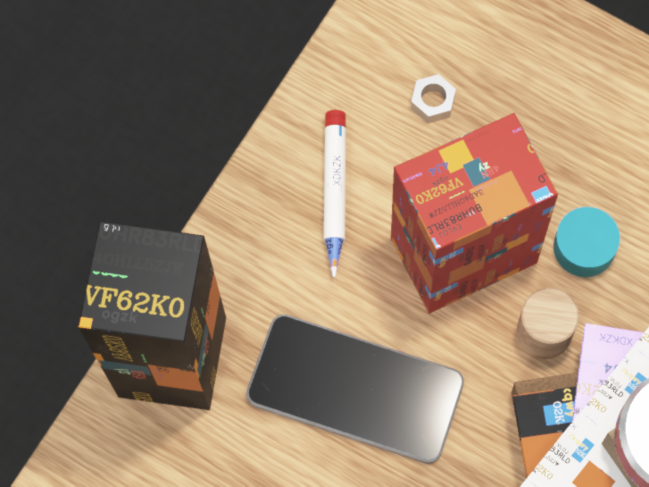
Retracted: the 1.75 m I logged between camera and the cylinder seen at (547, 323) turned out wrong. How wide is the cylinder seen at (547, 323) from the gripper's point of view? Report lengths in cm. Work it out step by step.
Distance from the camera ≈ 138.2 cm
Edges: (521, 312), (573, 333)
Apparent size = √((573 − 521)² + (333 − 312)²) = 56 px
Focal length ≈ 1850 px
Physical size = distance from the camera × apparent size / focal length = 138.2 × 56 / 1850 = 4.2 cm
